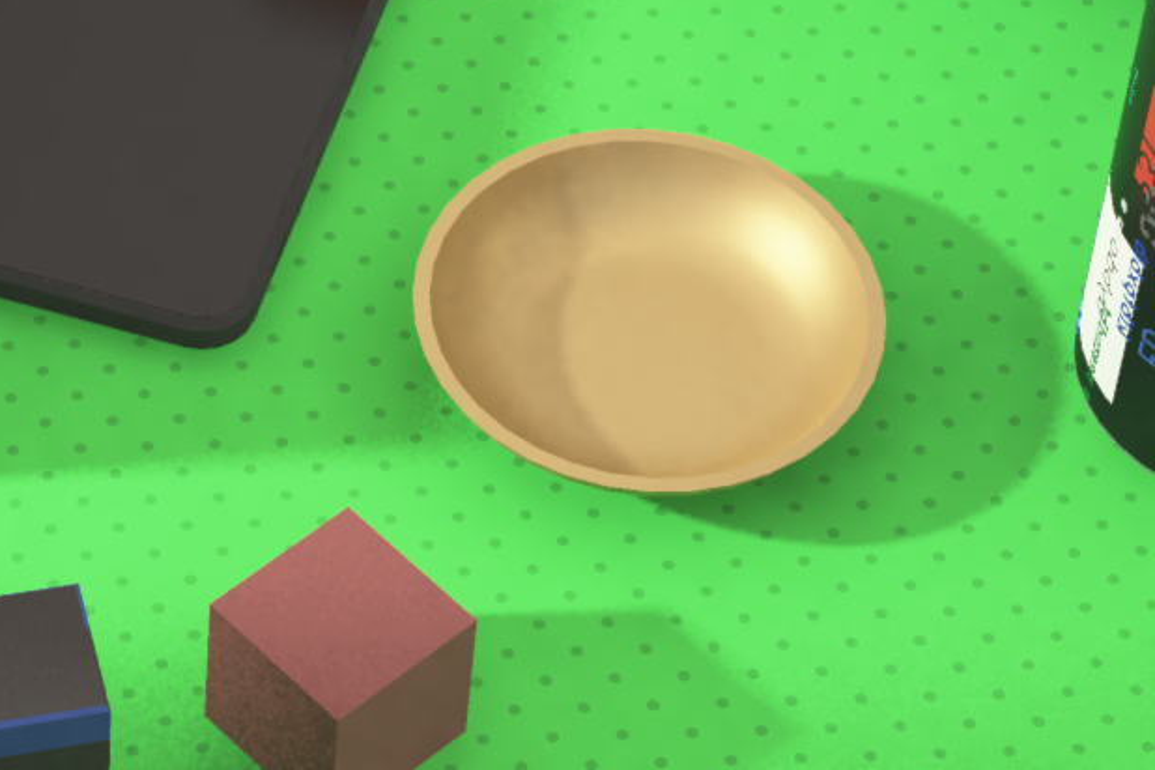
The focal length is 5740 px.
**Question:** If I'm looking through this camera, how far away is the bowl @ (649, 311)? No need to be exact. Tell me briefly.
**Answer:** The camera is 105 cm from the bowl @ (649, 311).

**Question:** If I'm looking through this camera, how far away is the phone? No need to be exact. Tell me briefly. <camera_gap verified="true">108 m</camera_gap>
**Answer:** It looks closer to 108 cm, so I'd double-check that 108 m.

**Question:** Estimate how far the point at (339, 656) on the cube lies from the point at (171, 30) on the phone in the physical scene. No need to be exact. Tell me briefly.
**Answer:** Roughly 17 cm in a straight line.

